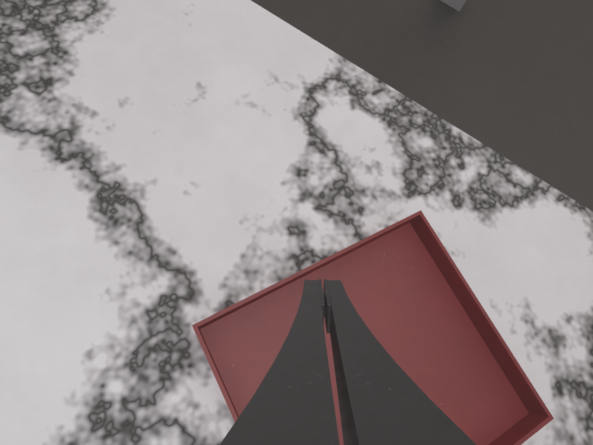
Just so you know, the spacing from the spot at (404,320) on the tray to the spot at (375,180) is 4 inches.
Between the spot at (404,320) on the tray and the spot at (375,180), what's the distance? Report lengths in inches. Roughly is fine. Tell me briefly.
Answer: Straight line: 4 inches.
